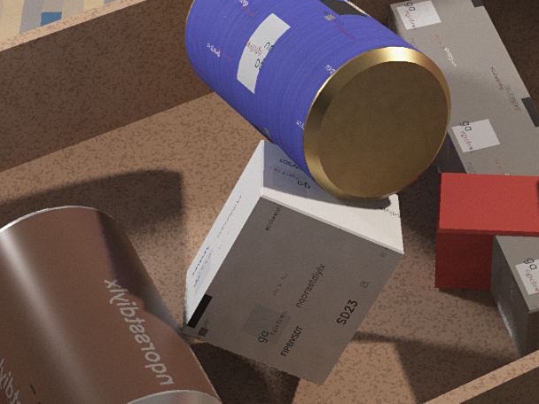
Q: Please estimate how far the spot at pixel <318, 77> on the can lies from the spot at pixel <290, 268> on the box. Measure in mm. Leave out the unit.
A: 76
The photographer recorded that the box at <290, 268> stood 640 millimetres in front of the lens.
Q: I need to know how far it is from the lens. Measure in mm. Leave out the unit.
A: 640
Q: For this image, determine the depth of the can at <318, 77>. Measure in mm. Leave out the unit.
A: 632
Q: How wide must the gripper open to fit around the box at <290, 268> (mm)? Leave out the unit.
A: 67
